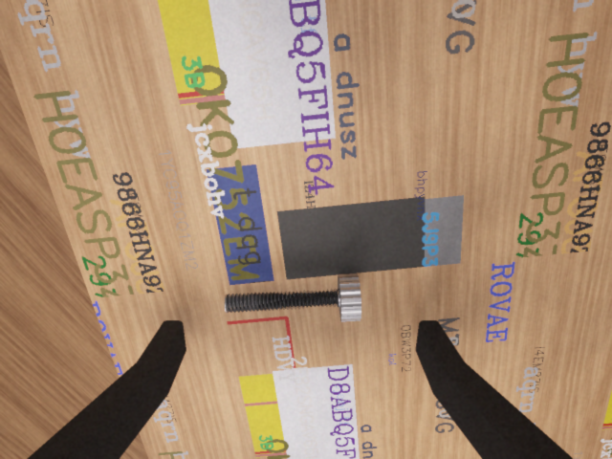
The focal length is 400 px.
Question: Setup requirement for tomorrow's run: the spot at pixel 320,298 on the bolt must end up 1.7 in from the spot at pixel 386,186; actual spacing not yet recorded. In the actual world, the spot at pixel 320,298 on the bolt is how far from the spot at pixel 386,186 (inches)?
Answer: Roughly 2 in in a straight line.

